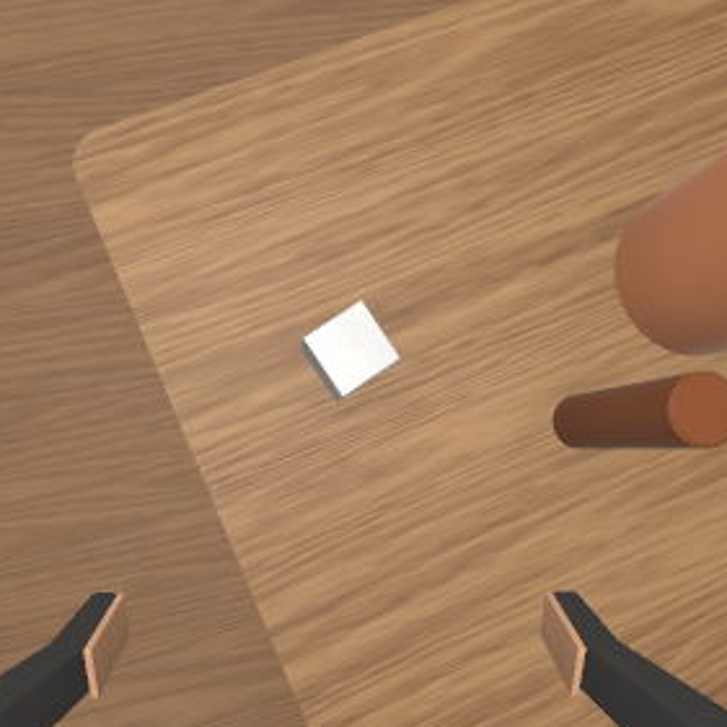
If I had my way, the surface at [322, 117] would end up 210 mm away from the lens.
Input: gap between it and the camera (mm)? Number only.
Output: 266
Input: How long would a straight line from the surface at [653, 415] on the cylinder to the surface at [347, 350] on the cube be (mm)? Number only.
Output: 108
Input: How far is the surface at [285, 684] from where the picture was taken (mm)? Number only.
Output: 227
